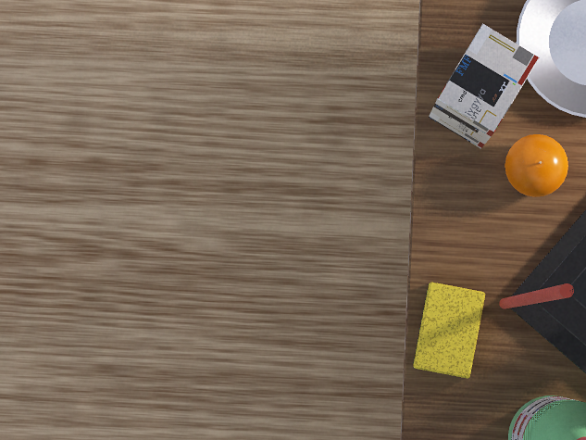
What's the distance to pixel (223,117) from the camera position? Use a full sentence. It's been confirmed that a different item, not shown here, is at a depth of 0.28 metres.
In camera coordinates, pixel (223,117) has a depth of 2.85 metres.

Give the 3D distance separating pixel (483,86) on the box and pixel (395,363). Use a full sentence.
The straight-line distance between pixel (483,86) on the box and pixel (395,363) is 0.86 metres.

